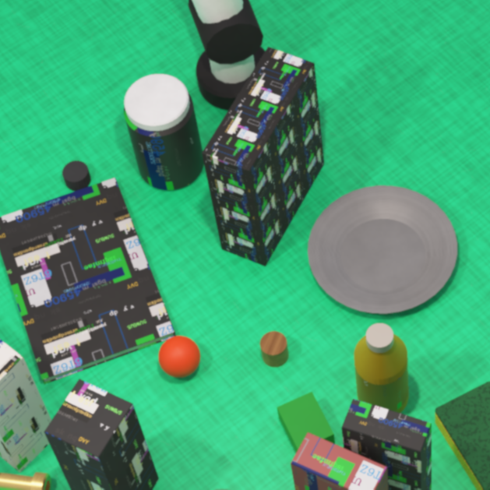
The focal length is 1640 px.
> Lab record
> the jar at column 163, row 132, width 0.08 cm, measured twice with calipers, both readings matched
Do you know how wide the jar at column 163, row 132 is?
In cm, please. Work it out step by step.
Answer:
0.08 cm can't be right, so I'll go by the picture.
Distance ≈ 199.4 cm
Endpoints: (130, 140), (196, 123)
Size in pixels = √((196 - 130)² + (140 - 123)²) = 68 px
True size = distance × size in pixels / focal length = 199.4 × 68 / 1640 = 8.3 cm
